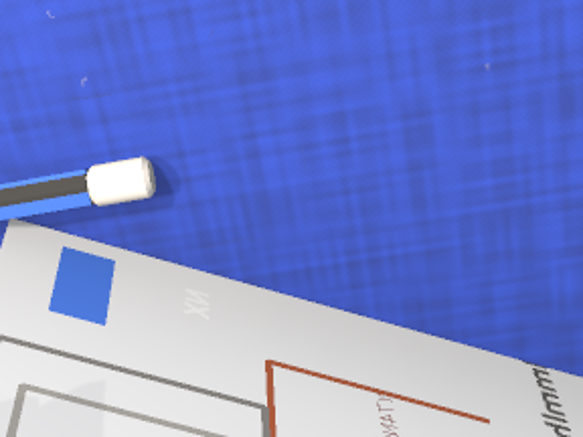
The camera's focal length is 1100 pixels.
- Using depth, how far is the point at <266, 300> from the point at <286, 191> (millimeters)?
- 24 mm
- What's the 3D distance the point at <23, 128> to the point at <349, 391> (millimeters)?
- 80 mm
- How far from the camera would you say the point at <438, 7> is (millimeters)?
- 200 mm
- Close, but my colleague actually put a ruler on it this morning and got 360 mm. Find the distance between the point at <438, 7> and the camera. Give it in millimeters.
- 360 mm
